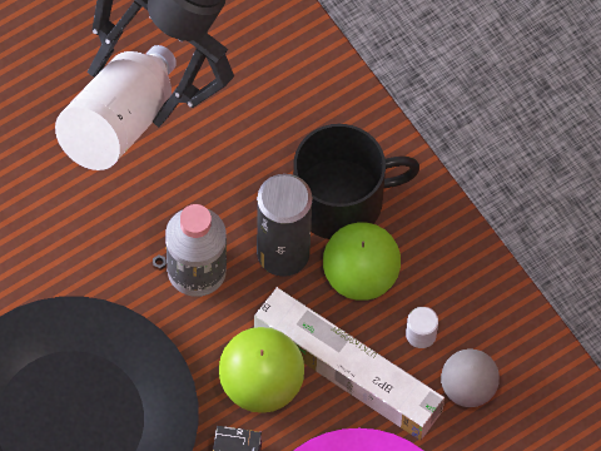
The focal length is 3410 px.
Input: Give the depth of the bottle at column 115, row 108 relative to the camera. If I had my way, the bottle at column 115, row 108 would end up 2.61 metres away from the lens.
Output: The bottle at column 115, row 108 sits about 3.17 metres away.
